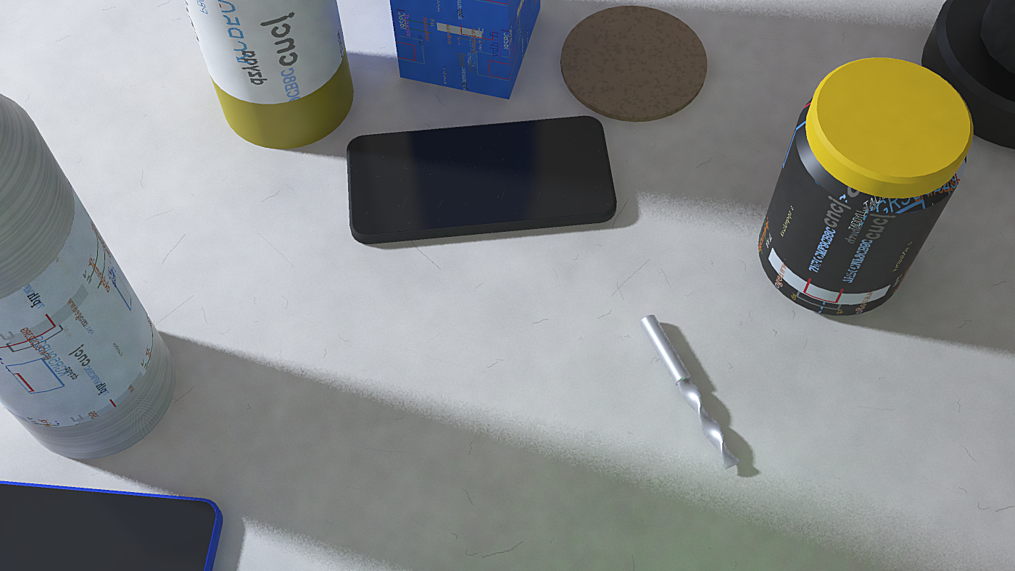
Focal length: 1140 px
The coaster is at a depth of 26 inches.
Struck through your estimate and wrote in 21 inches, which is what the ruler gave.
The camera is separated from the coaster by 21 inches.
